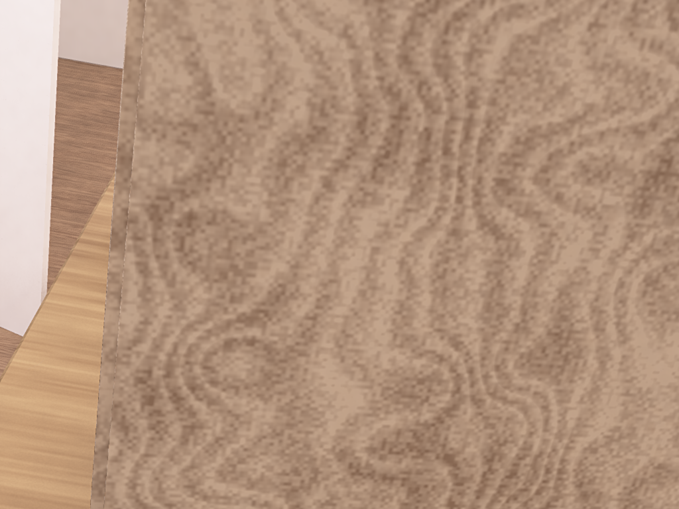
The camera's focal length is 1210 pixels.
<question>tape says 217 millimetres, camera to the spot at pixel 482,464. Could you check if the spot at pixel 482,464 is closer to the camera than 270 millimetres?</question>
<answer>Yes</answer>
